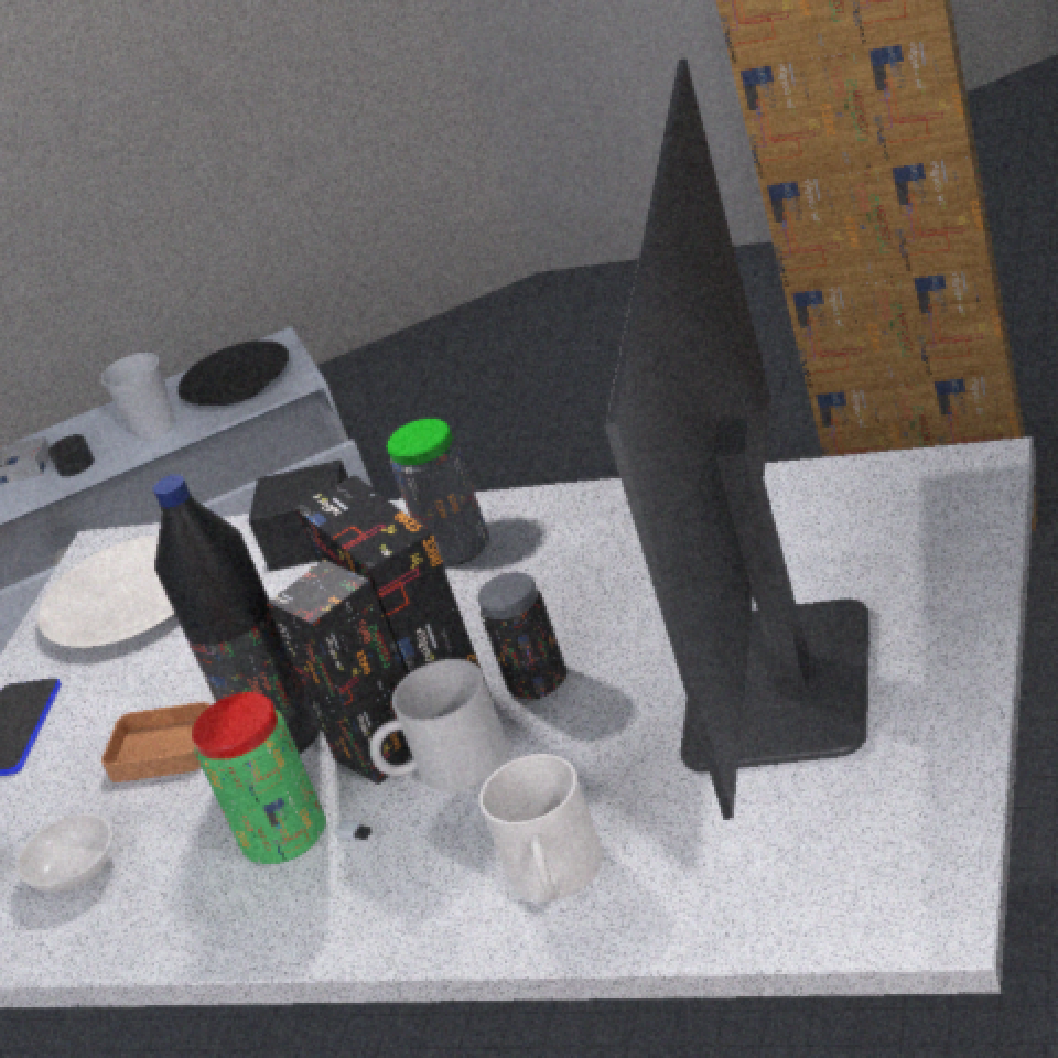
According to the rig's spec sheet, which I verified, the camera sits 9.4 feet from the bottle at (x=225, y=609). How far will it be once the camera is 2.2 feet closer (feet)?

7.2

